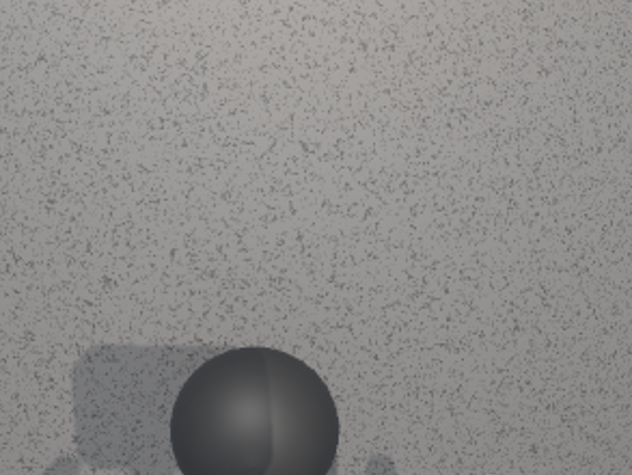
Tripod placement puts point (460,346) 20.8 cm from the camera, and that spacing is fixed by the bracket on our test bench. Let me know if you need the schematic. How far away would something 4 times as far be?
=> That would be 83.2 cm.
